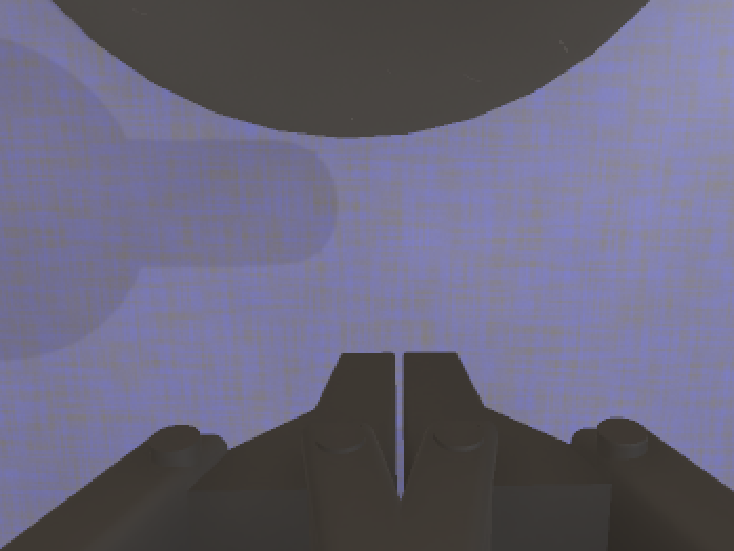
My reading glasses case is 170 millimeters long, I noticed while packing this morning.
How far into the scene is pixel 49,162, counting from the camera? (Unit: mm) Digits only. 209
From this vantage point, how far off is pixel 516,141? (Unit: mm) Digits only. 198
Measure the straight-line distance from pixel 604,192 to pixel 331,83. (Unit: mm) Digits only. 76
